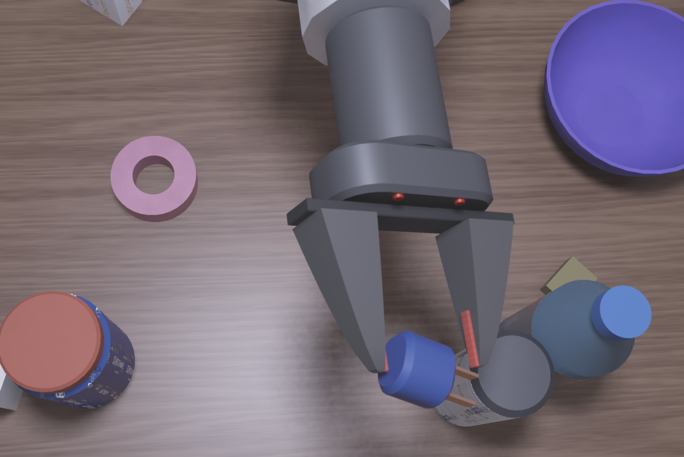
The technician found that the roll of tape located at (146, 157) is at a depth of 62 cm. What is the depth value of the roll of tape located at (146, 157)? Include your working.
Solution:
Depth ≈ 62.0 cm (your figure)
Answer: 62.0 cm
